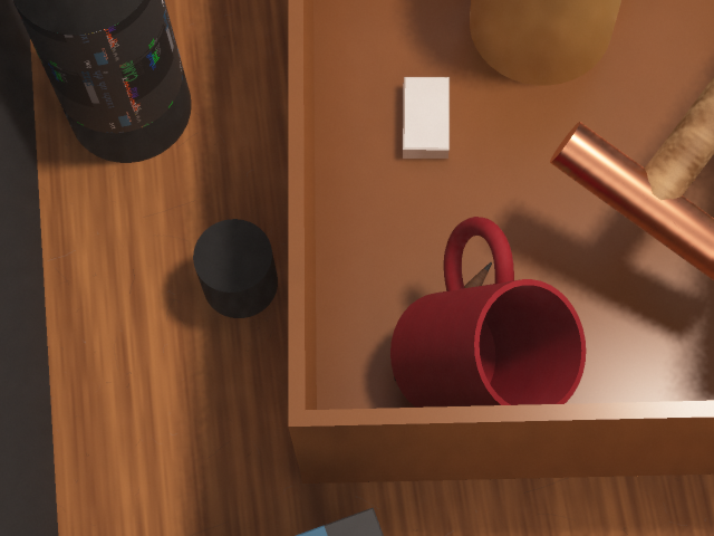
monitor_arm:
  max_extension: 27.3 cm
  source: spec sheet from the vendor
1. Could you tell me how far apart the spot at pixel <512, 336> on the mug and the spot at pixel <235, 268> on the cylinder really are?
~15.8 cm
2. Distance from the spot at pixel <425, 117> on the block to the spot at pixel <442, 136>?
~1.6 cm
